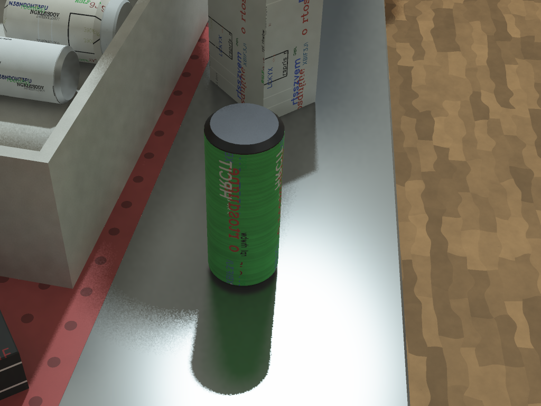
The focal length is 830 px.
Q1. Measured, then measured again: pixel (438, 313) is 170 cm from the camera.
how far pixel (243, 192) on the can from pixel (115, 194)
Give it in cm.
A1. As the crow flies, pixel (243, 192) on the can to pixel (115, 194) is 17 cm.

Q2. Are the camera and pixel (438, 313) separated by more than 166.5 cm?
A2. yes

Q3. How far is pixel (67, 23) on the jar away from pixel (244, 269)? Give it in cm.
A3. Taking depth into account, pixel (67, 23) on the jar and pixel (244, 269) are 33.7 cm apart.

